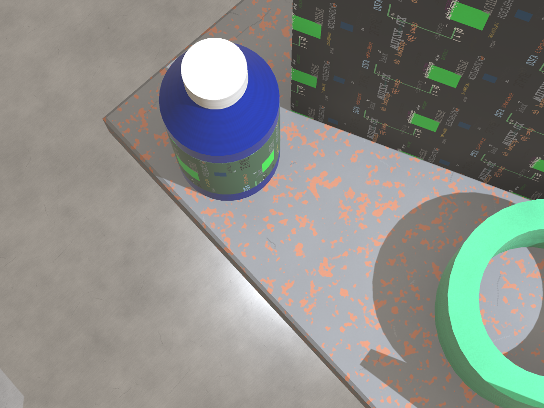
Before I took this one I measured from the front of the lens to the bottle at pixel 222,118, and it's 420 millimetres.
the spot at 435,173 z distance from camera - 510 millimetres
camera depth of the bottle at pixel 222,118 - 420 millimetres
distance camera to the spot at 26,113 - 1112 millimetres
